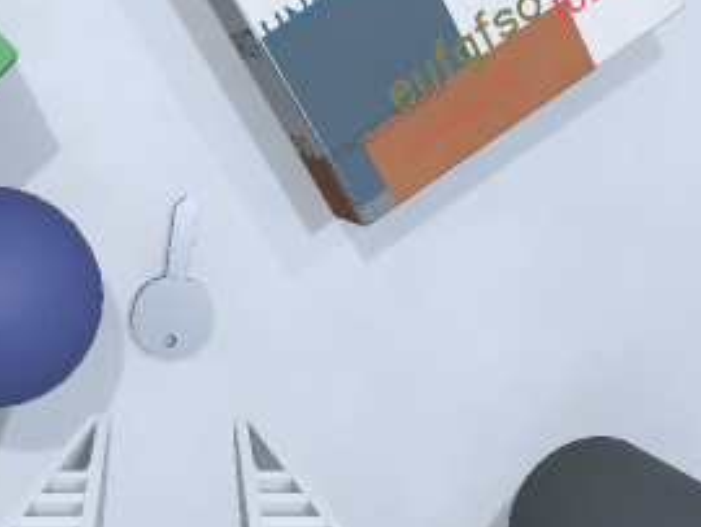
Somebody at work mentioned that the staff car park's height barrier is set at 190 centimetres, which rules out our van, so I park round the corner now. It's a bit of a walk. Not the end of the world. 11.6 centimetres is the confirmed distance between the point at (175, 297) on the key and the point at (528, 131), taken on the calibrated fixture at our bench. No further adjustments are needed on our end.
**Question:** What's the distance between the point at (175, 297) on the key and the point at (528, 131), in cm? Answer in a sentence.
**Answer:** I get 11.6 centimetres.

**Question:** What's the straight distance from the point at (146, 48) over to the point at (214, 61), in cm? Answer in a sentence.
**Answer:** It comes to 1.9 centimetres.

